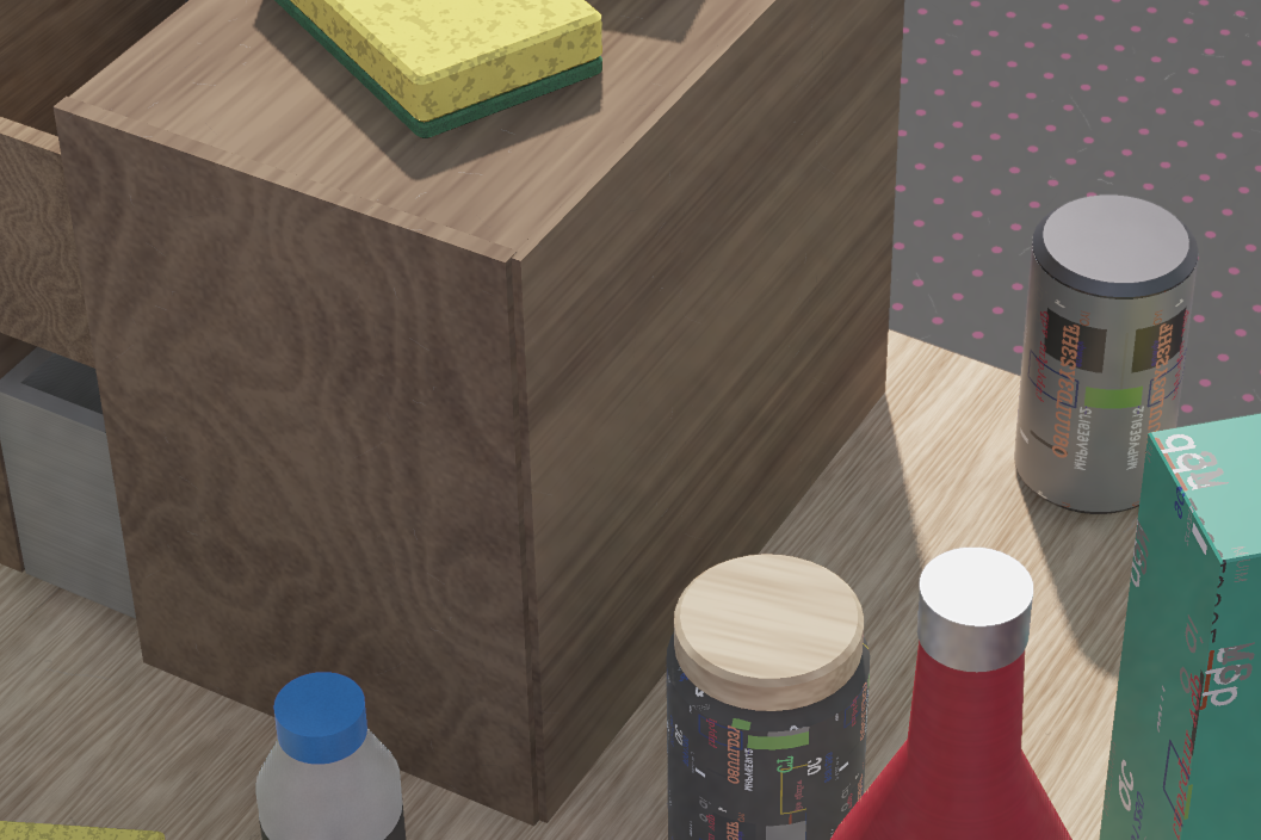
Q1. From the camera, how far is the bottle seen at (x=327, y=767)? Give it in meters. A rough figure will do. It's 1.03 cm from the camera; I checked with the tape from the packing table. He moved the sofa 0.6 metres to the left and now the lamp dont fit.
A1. About 1.03 metres, going by the photo. Is 1.03 cm a typo?

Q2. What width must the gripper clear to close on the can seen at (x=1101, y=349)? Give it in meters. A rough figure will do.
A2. About 0.06 metres

